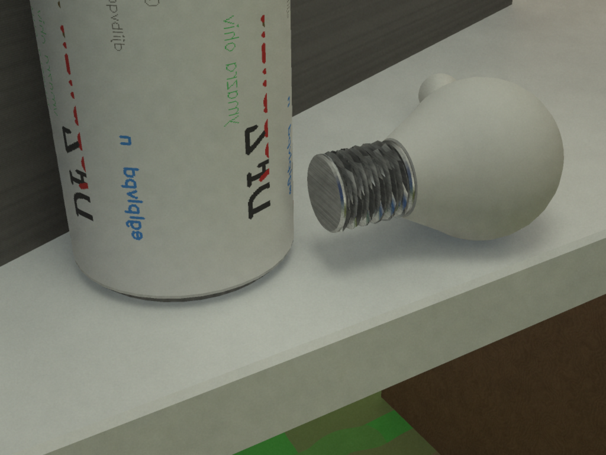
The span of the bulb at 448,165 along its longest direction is 74 mm.
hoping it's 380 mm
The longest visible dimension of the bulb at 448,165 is 74 mm.
